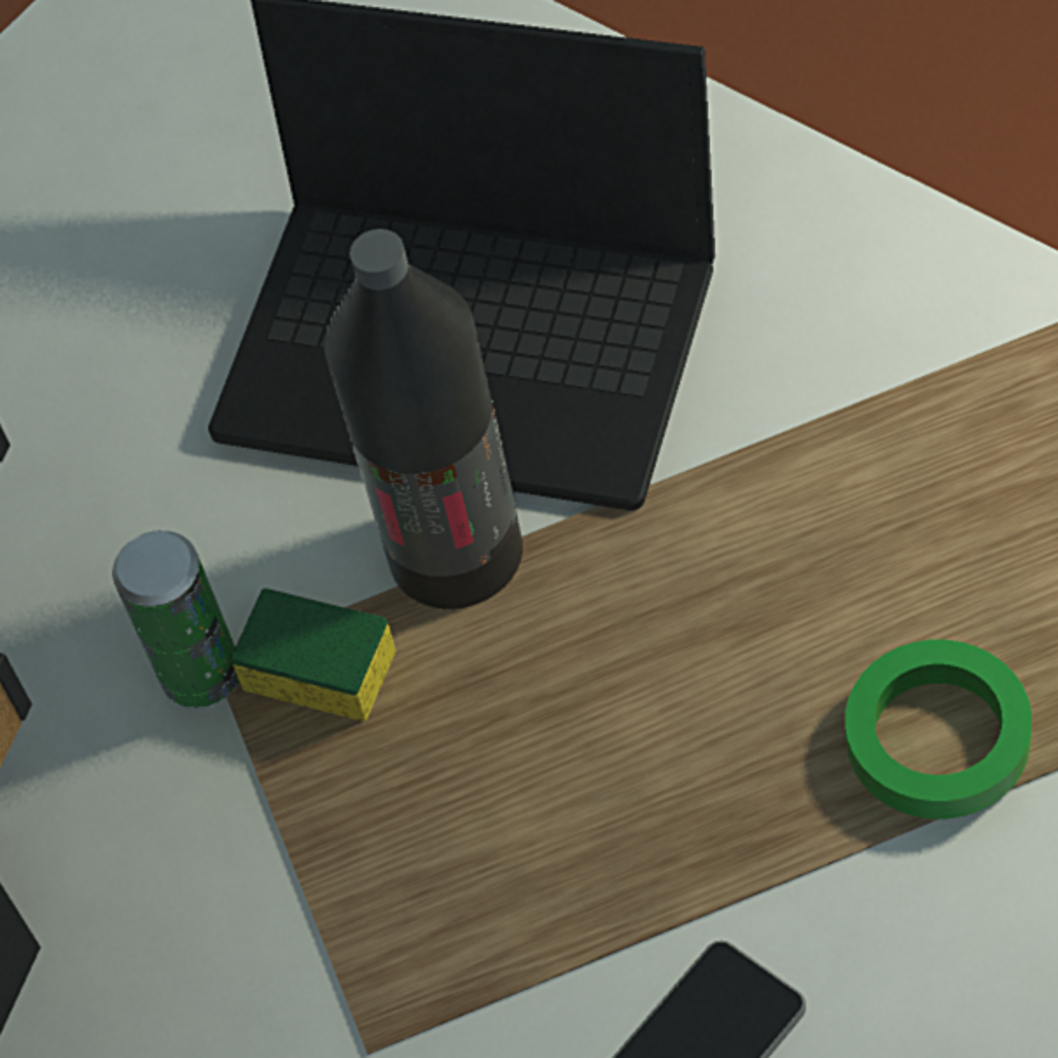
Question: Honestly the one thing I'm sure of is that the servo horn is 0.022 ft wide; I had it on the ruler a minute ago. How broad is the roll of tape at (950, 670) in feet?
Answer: 0.4

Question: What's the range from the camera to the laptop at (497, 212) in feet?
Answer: 6.4

